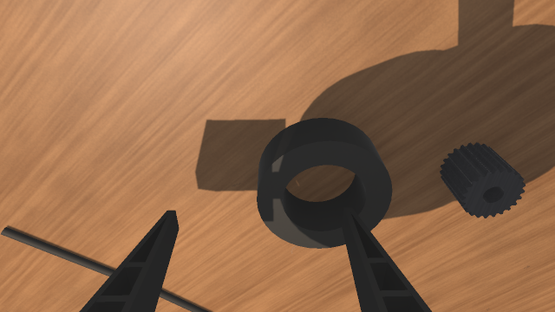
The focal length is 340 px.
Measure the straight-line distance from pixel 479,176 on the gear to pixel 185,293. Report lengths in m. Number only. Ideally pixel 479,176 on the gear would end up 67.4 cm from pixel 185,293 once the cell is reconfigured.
0.154
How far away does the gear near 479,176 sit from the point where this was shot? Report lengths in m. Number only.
0.126
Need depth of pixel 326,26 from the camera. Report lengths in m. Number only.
0.117
